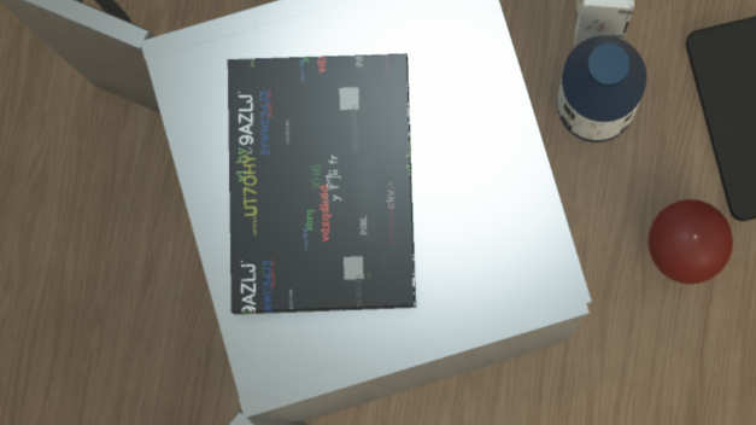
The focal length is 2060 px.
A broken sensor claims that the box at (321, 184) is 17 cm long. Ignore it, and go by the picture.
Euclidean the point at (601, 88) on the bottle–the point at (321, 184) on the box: 33 cm
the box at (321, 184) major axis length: 16 cm
